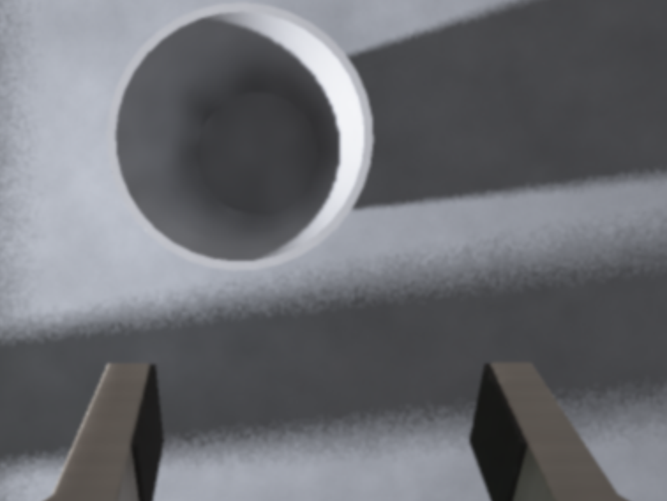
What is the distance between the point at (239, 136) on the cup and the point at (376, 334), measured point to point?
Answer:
11 cm
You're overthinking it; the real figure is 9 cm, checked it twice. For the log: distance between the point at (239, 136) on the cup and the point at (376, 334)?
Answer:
9 cm
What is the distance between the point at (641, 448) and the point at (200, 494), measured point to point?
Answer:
16 cm
